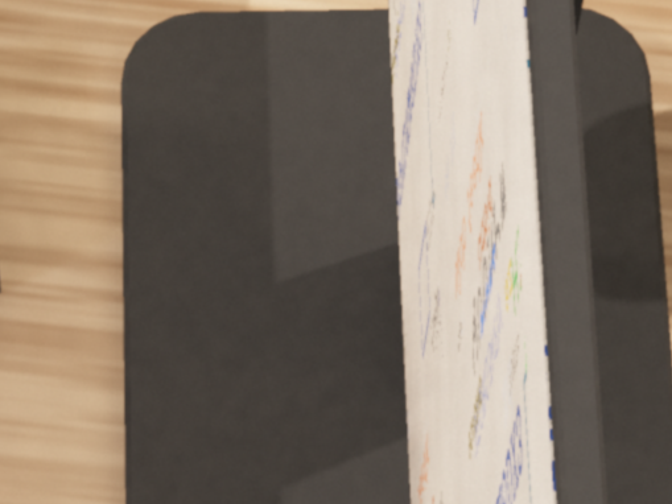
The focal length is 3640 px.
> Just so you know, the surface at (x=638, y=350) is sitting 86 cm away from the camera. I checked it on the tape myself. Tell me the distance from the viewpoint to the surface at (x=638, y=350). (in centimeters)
86 cm
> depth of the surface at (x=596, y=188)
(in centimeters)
87.7 cm
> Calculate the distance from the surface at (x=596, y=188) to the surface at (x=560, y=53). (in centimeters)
37 cm
